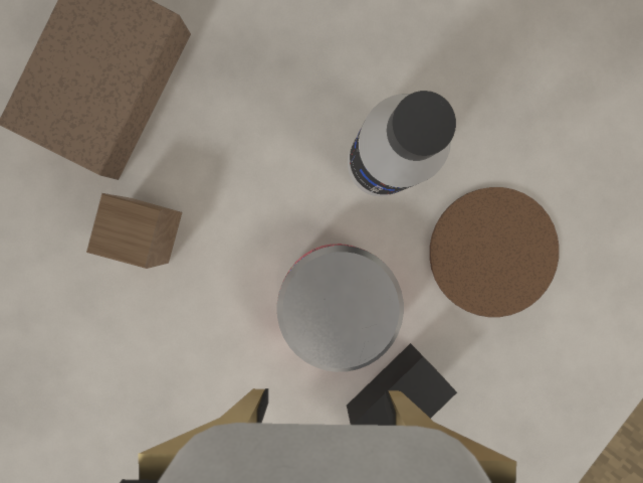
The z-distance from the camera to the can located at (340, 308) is 0.24 meters.
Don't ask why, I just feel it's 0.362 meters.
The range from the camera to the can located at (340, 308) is 0.24 meters.
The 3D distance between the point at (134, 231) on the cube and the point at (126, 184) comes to 0.057 meters.
